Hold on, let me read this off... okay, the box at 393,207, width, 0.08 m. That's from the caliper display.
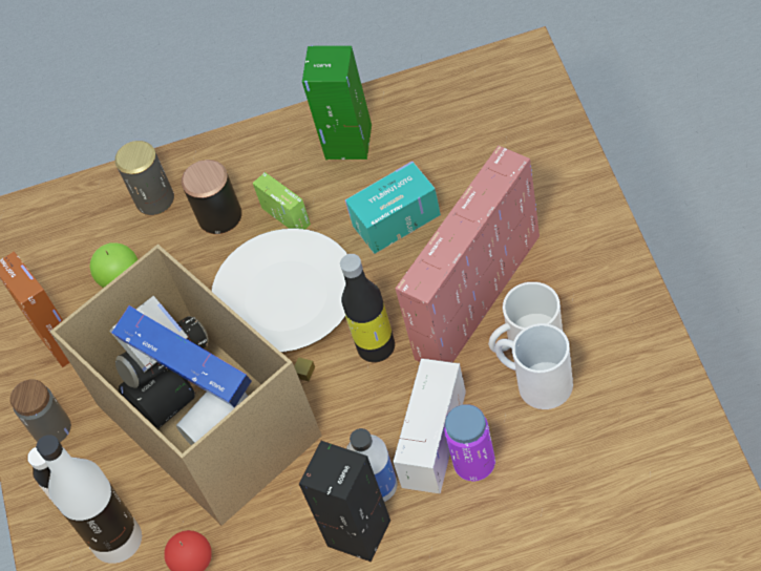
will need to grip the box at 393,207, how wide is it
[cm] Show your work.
True span ~ 8.0 cm, as given
No estimate is needed, so the answer is 8.0 cm.
